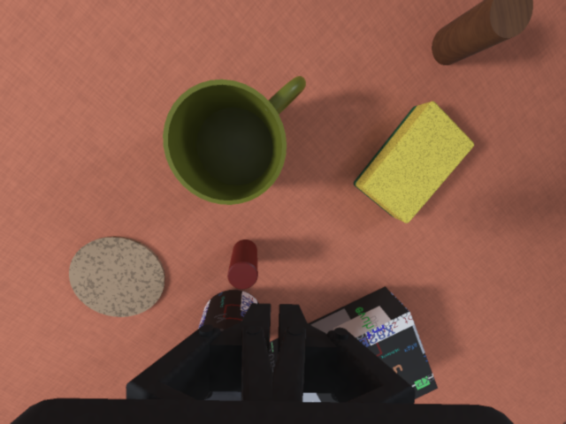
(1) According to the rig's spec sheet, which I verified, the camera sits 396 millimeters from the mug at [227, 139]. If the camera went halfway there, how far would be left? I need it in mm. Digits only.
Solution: 198
